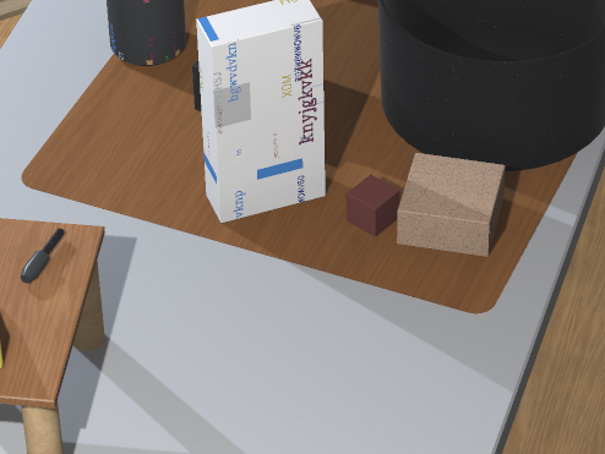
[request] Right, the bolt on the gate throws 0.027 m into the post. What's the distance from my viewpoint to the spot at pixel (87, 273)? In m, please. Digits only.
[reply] 1.92
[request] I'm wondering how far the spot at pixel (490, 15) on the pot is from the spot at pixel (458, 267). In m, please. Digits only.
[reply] 0.31
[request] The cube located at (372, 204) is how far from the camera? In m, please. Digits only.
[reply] 2.08
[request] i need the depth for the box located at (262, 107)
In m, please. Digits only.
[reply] 2.05
